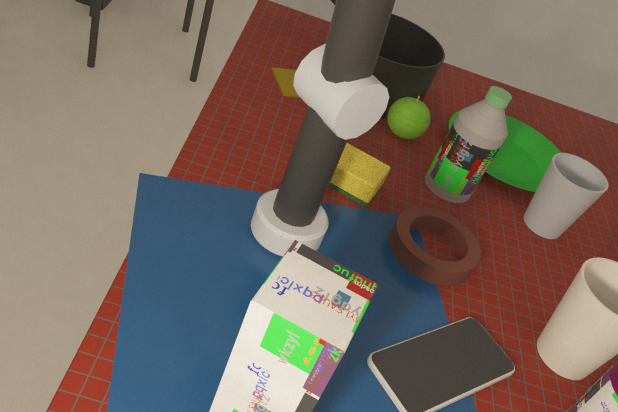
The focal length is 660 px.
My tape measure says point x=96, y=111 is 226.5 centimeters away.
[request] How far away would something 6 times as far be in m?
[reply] 13.59
